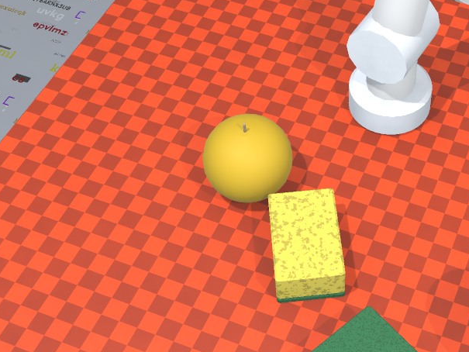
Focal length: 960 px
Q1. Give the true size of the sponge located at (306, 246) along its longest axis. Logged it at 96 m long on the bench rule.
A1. That 96 m doesn't fit this picture. I'd estimate 96 mm.

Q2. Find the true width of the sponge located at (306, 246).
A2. 58 mm

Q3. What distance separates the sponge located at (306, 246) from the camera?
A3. 821 mm

